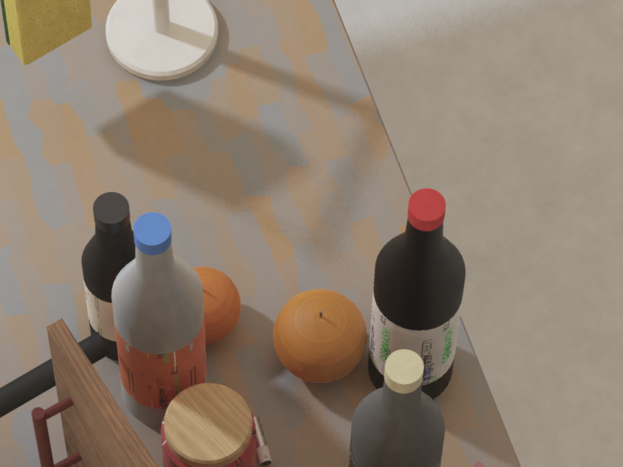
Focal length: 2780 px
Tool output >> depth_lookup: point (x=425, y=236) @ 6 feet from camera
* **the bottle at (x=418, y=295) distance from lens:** 6 feet
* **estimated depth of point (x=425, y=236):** 6 feet
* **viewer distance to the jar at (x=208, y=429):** 6 feet
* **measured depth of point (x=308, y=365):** 7 feet
